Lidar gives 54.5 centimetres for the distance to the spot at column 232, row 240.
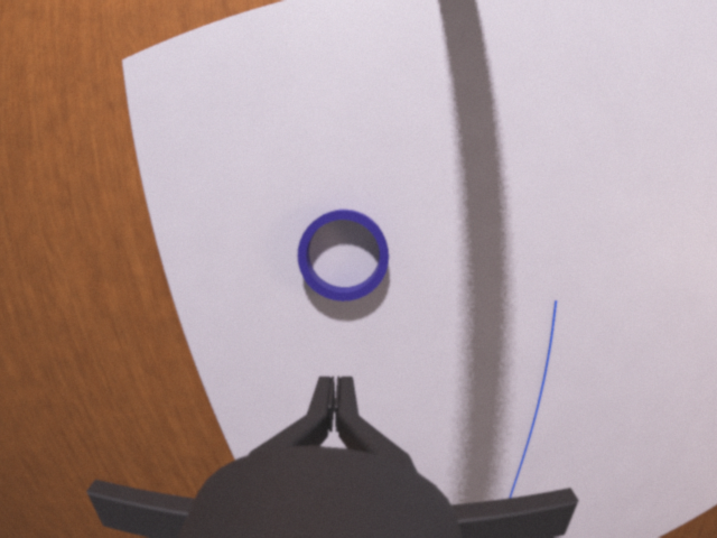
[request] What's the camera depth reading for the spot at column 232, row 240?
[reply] The depth is 54.5 centimetres.
